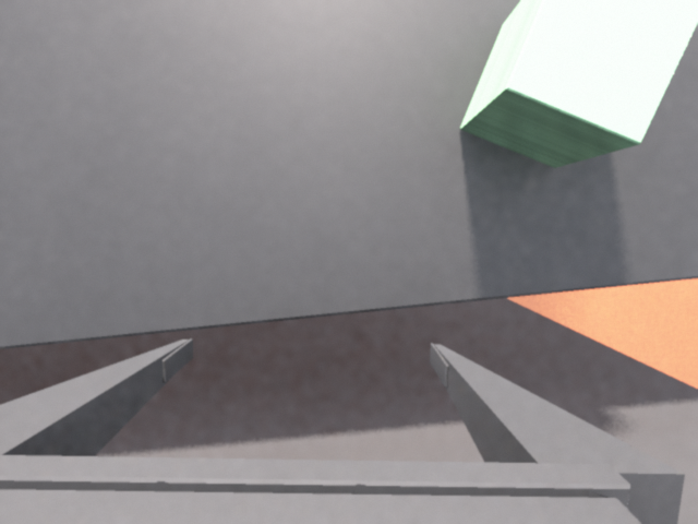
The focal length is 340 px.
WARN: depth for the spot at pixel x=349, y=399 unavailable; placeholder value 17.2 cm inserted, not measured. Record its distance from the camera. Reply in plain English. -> About 27 cm.
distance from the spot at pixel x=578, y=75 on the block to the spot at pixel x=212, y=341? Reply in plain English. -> Around 46.7 cm.
